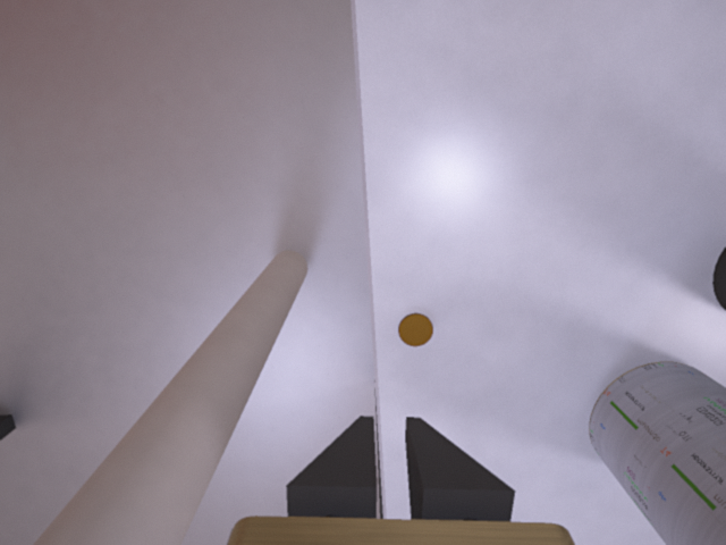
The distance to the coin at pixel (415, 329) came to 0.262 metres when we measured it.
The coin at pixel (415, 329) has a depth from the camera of 0.262 metres.
